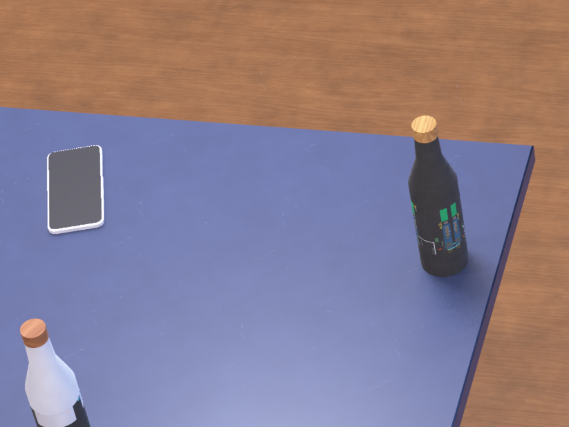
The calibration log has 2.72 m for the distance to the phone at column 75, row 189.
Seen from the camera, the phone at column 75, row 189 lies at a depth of 2.72 m.
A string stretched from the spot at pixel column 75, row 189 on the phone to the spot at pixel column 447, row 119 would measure 0.92 m.
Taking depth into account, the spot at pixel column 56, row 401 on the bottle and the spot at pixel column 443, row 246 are 0.42 m apart.
